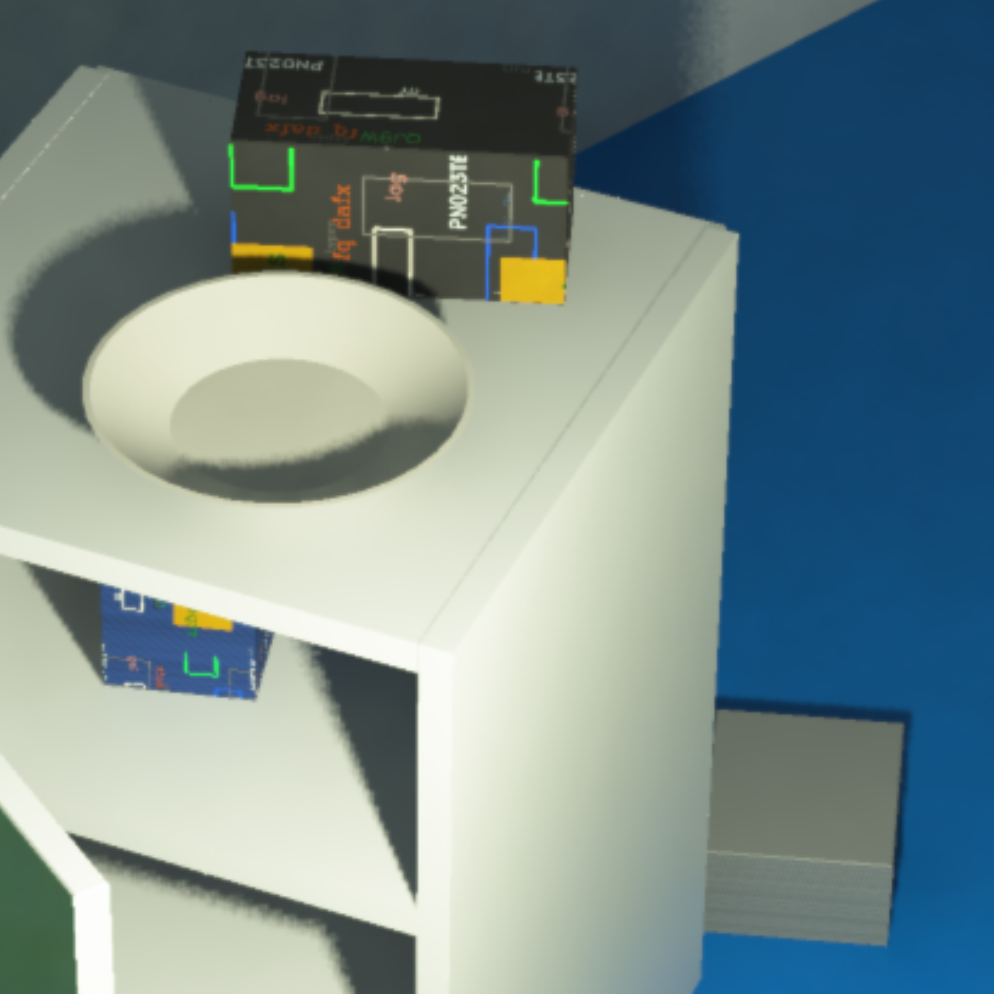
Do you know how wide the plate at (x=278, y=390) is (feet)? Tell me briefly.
0.5 feet wide.
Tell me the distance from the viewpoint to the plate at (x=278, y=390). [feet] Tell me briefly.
Roughly 7.5 feet from the viewpoint.
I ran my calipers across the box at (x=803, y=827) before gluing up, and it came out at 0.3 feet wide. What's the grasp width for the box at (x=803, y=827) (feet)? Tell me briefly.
That's given as 0.3 feet.
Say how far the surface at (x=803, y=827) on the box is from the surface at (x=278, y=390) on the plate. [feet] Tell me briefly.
1.7 feet
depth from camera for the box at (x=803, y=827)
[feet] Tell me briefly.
It's 9.3 feet away.
